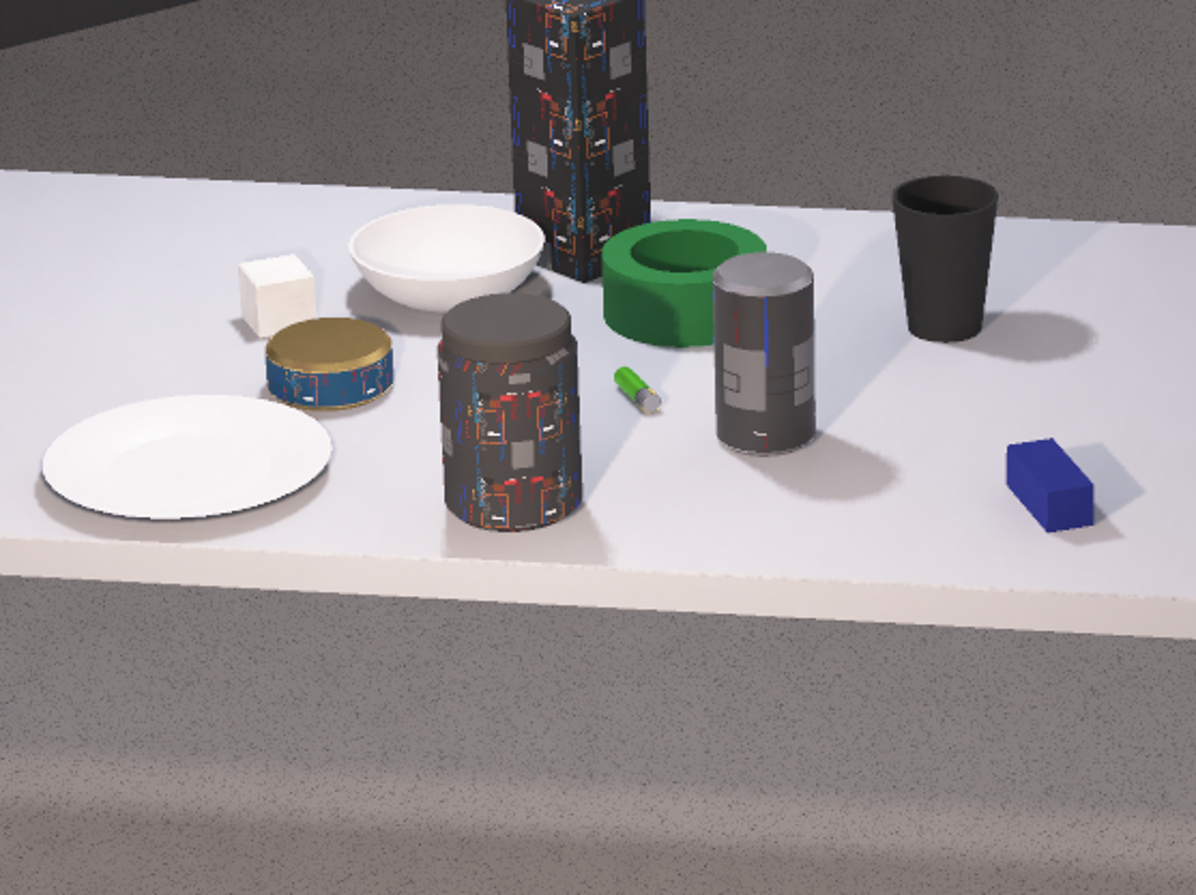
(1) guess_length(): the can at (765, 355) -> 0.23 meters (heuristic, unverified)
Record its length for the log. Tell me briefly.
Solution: Around 0.13 meters, longest side.
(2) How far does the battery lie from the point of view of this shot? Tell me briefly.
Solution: 3.04 meters, roughly.
